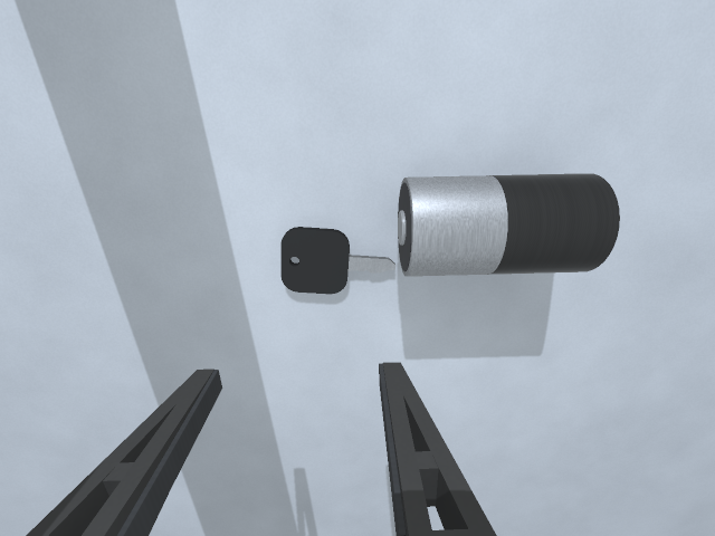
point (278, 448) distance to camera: 0.173 m
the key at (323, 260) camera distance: 0.131 m
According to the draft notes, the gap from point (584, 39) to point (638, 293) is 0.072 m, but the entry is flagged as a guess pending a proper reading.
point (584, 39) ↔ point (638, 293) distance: 0.103 m
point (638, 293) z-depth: 0.144 m
